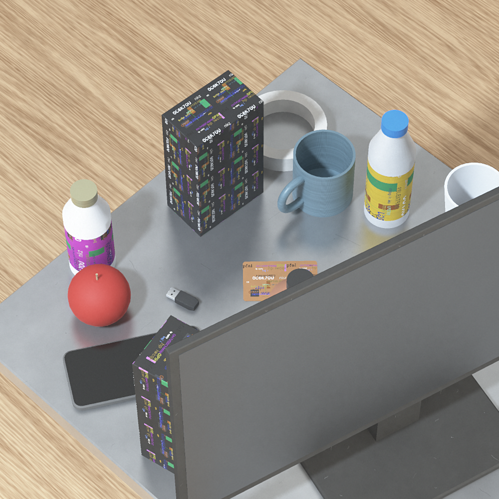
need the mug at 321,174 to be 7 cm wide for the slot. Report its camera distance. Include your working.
Physical size ≈ 7.1 cm
Edge pixels: (292, 169), (353, 177)
Size in the image = √((353 - 292)² + (177 - 169)²) = 62 px
Focal length ≈ 1950 px
Distance from the camera = focal length · physical size / size in the image = 1950 · 7.1 / 62 = 223.3 cm
